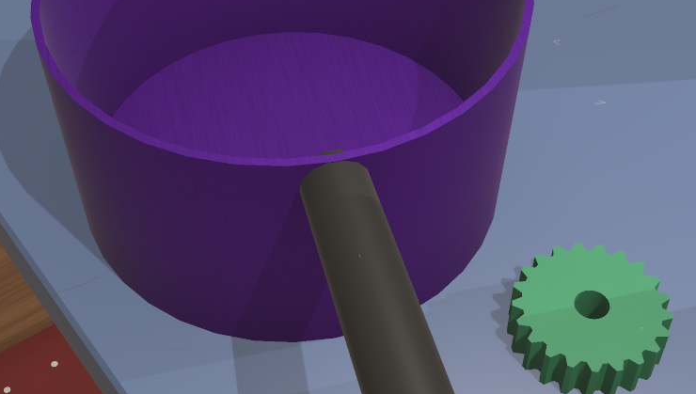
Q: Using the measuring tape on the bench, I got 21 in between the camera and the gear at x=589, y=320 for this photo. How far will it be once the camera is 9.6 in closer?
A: 11.4 in
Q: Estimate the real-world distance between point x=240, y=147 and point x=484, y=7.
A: about 5.7 in
